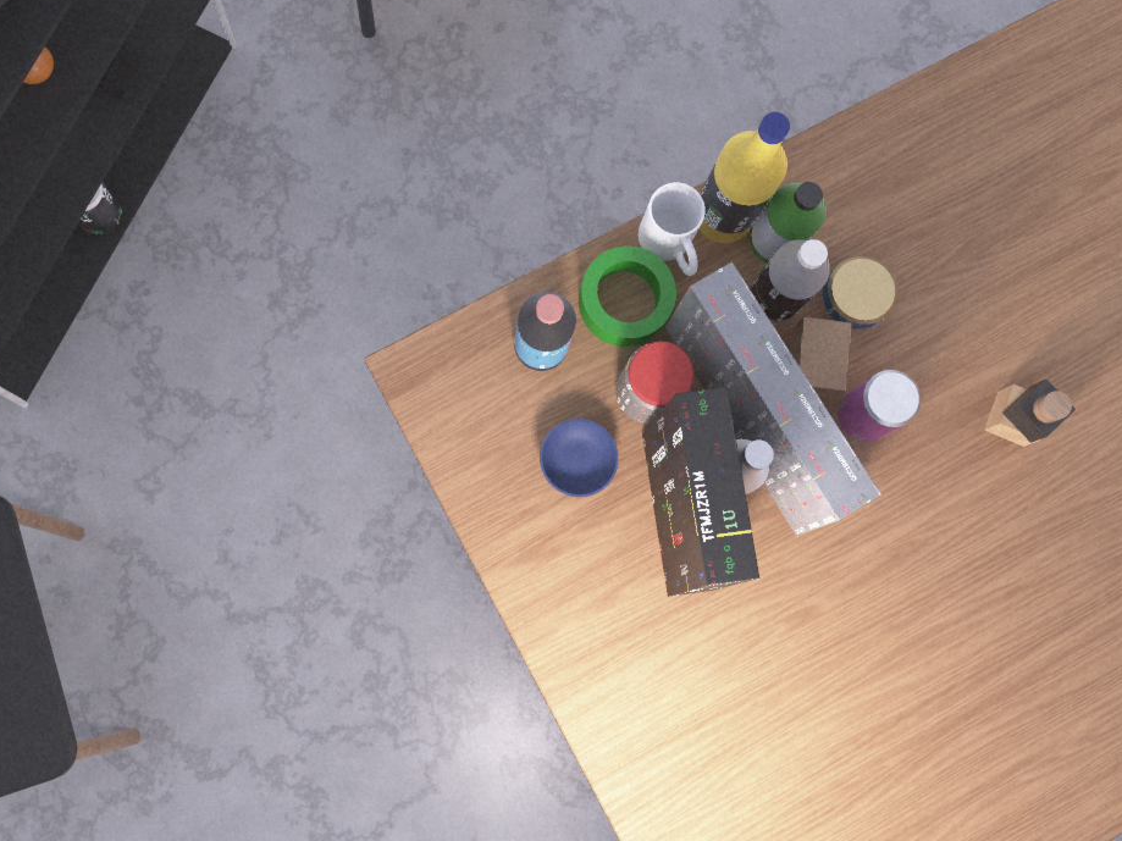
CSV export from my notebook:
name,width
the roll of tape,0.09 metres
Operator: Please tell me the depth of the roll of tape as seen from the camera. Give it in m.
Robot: About 1.38 metres
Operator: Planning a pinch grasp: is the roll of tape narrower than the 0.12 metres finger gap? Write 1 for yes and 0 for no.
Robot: 1
